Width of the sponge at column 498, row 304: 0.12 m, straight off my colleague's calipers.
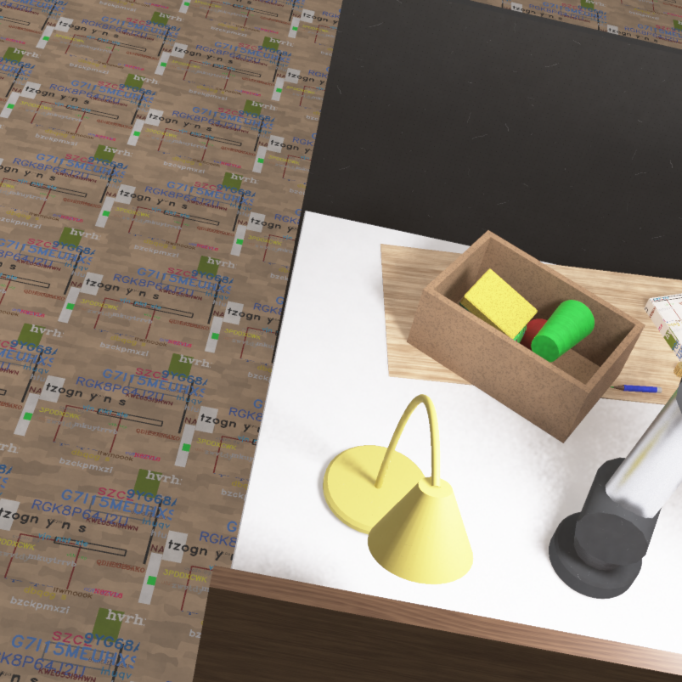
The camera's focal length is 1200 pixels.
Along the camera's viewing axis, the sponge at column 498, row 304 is 2.26 m out.
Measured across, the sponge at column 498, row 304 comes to 0.12 m.
